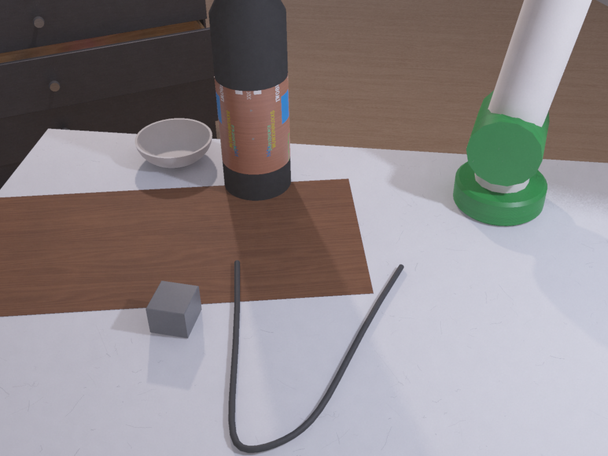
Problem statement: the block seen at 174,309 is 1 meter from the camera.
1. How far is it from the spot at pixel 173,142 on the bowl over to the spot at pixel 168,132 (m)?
around 0.021 m
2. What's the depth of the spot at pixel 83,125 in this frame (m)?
around 2.729 m
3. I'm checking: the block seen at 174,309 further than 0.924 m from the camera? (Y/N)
Y
